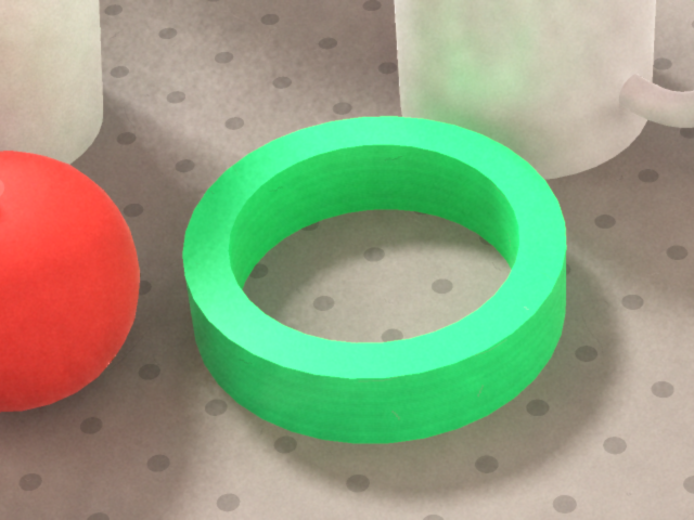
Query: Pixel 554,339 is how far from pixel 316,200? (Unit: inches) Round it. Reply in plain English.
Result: Looks like 3 in.
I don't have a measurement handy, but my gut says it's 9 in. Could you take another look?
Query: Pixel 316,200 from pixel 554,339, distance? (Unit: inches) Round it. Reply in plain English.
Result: approx 3 in
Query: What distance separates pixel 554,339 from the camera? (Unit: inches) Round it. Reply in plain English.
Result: Its depth is about 22 in.
